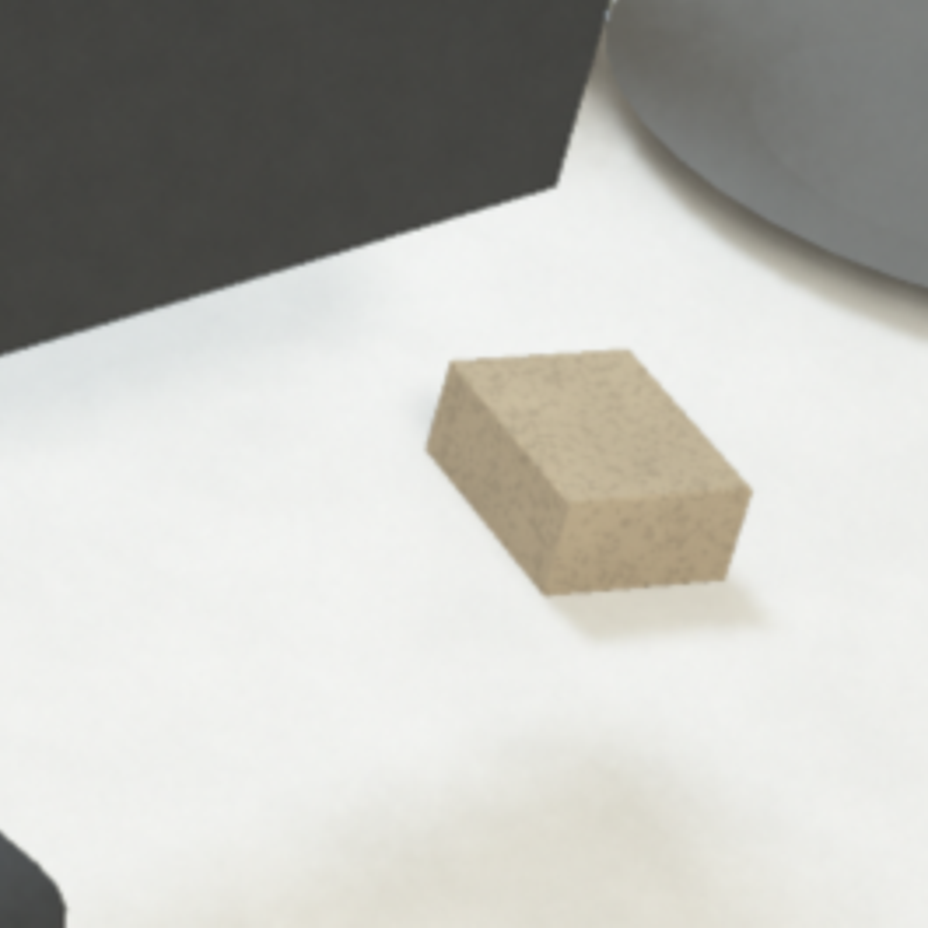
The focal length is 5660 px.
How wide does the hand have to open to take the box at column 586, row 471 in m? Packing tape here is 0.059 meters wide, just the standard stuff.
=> 0.07 meters.
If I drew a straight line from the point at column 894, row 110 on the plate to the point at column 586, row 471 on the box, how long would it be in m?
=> 0.31 meters.
